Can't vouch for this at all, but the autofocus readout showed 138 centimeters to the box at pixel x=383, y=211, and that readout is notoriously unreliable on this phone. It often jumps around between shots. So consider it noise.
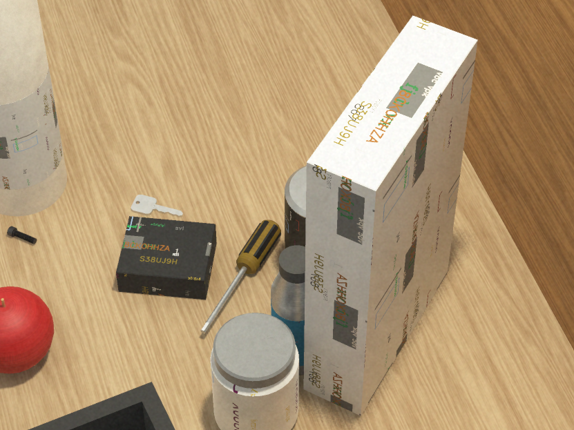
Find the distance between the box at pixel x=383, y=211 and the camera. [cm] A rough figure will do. 114
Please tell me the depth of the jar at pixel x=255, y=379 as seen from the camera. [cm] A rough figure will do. 123
